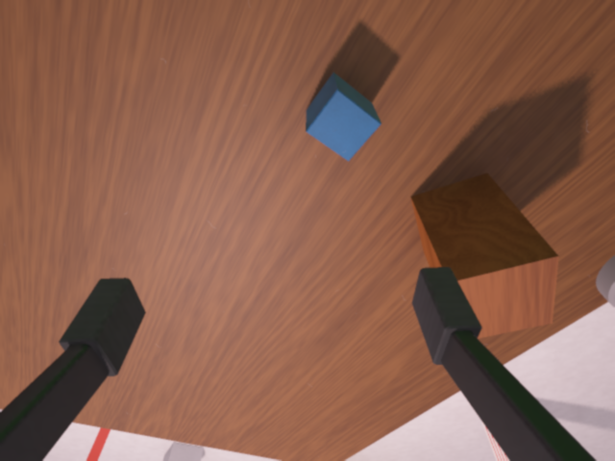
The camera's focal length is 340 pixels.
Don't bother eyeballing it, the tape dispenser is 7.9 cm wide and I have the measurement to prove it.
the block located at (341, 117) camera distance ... 19 cm
